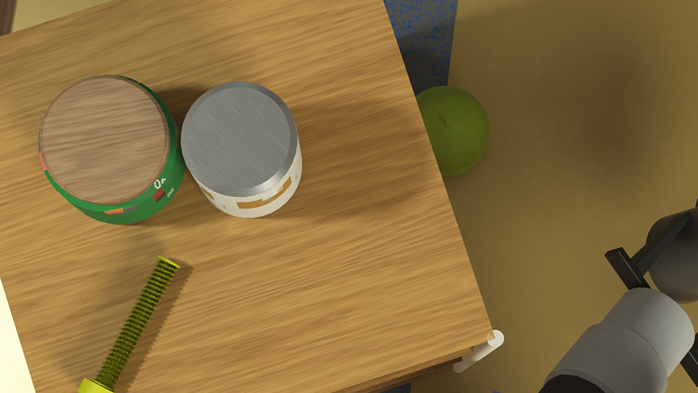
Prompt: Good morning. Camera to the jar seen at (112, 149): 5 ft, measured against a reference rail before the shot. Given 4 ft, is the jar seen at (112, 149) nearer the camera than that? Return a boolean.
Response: false

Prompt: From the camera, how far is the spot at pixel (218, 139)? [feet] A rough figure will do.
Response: 5

